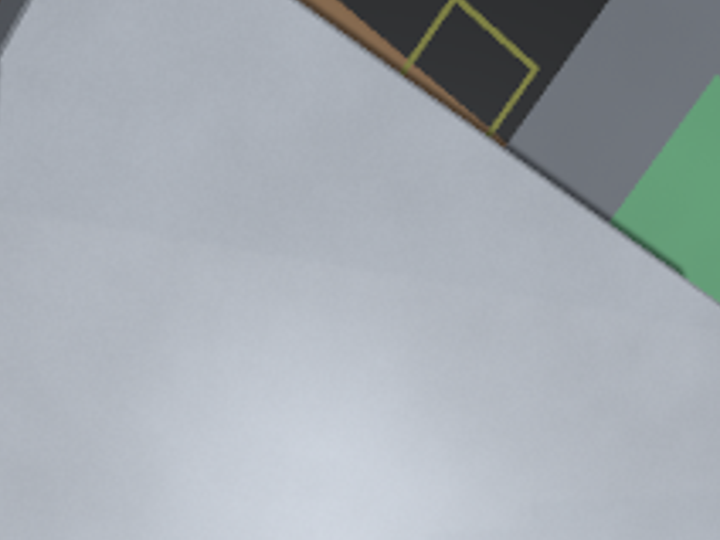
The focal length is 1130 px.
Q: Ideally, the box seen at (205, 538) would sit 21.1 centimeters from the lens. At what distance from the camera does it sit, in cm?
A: The camera sees the box seen at (205, 538) at a depth of 21.5 centimeters.
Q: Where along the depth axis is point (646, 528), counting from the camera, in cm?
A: Measured from the camera, point (646, 528) is 25.6 centimeters away.
